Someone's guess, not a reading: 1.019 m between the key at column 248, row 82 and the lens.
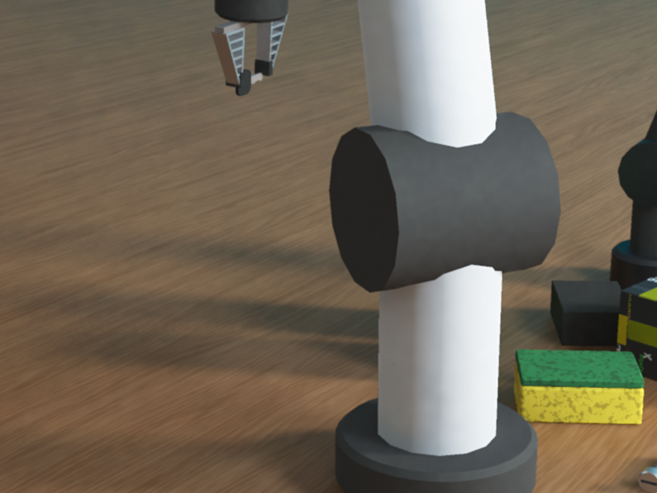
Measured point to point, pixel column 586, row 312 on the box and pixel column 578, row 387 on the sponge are 0.149 m apart.
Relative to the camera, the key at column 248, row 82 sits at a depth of 1.421 m.
